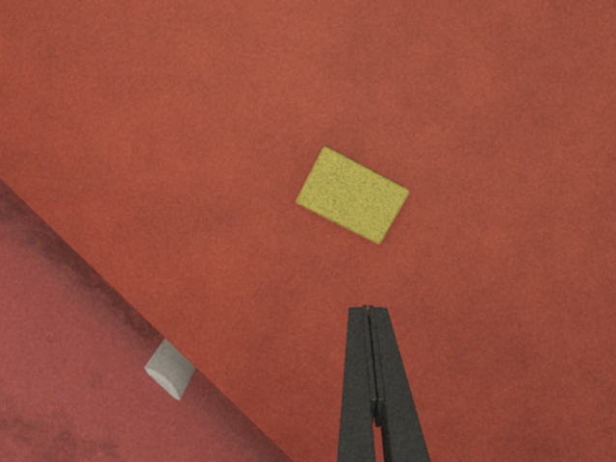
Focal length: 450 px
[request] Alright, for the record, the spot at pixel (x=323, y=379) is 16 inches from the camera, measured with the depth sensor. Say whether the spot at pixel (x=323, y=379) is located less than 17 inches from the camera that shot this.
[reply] yes
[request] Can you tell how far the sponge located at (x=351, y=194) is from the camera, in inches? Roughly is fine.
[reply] 13 inches
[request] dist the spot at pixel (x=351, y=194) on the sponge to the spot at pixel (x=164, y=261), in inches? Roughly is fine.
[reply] 7 inches
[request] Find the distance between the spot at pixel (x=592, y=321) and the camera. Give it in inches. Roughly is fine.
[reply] 15 inches
